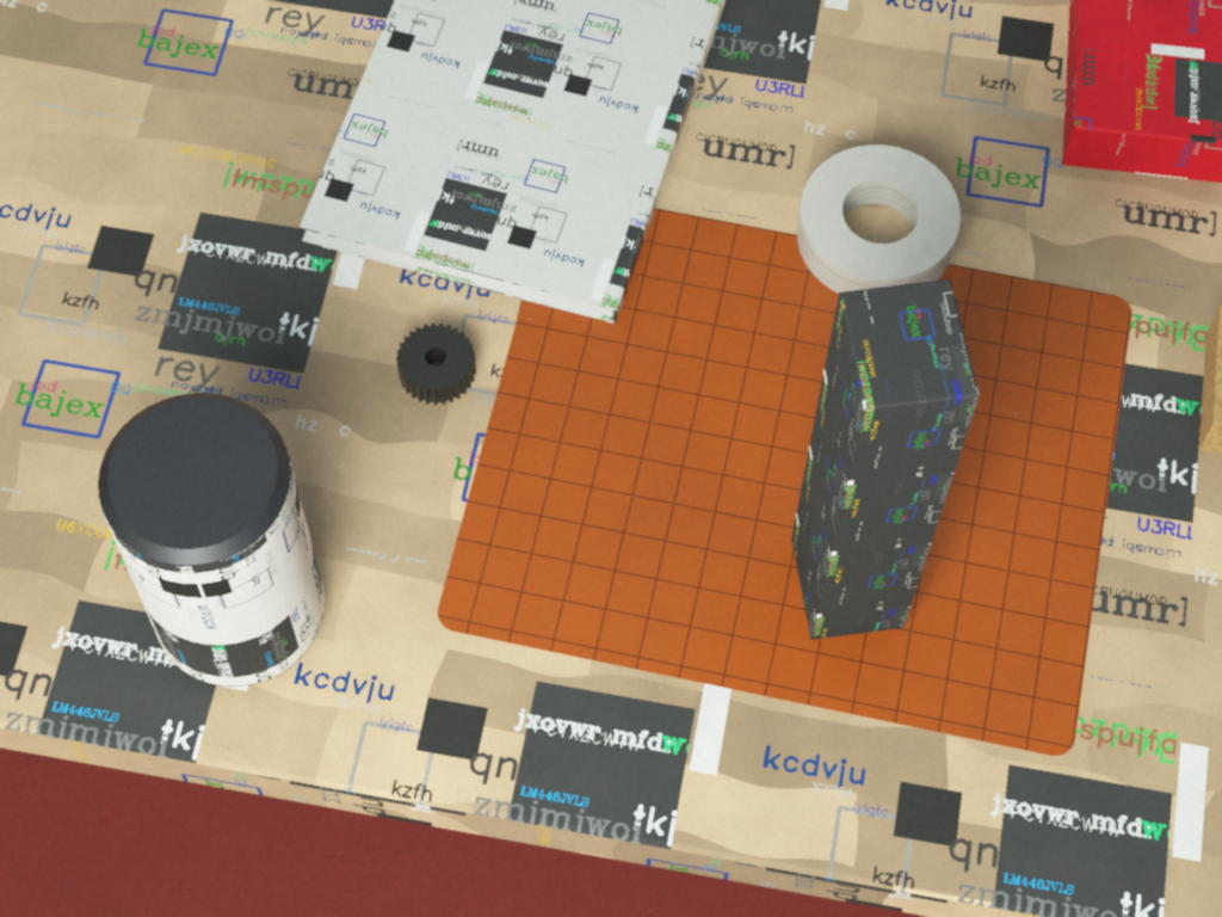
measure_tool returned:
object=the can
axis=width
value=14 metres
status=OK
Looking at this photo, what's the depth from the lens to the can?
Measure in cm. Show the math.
14 metres can't be right, so I'll go by the picture.
Real size ≈ 6.3 cm
Edge pixels: (125, 565), (303, 514)
Apparent size = √((303 − 125)² + (565 − 514)²) = 185 px
Focal length ≈ 2280 px
Distance = focal length × real size ÷ apparent size = 2280 × 6.3 ÷ 185 = 77.6 cm
